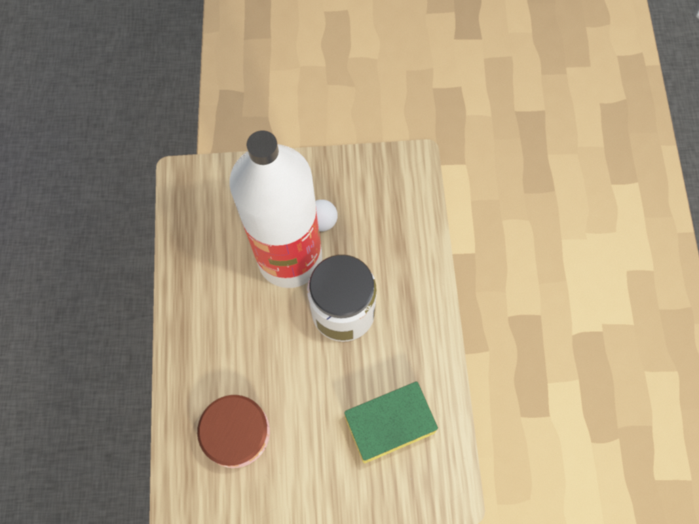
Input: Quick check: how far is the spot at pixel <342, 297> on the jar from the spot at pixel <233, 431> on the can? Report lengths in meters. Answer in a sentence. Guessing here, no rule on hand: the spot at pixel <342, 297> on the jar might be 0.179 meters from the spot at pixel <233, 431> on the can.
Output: The Euclidean distance from the spot at pixel <342, 297> on the jar to the spot at pixel <233, 431> on the can measures 0.21 meters.
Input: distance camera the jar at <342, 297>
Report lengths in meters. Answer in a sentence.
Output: The z-distance from the camera to the jar at <342, 297> is 0.881 meters.
